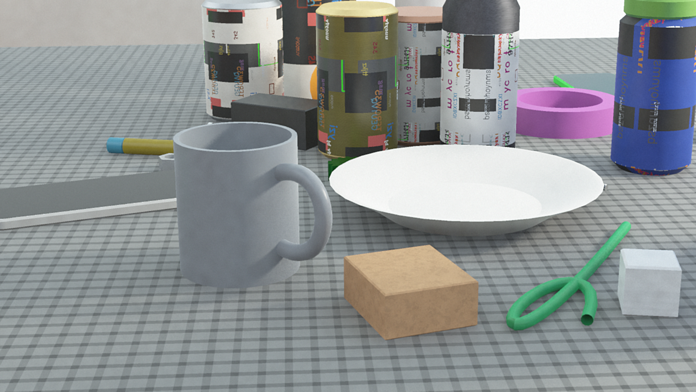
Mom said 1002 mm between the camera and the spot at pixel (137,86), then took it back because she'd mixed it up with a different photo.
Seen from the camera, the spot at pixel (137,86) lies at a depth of 1193 mm.
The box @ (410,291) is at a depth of 558 mm.
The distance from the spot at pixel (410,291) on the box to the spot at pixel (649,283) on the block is 129 mm.
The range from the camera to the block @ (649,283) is 581 mm.
